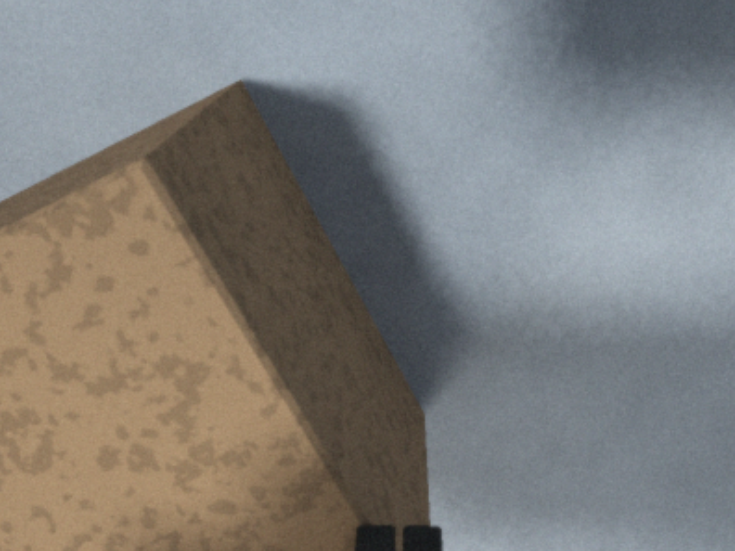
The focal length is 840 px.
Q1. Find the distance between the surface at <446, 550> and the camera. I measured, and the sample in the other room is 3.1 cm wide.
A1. I'd say 17.4 cm.

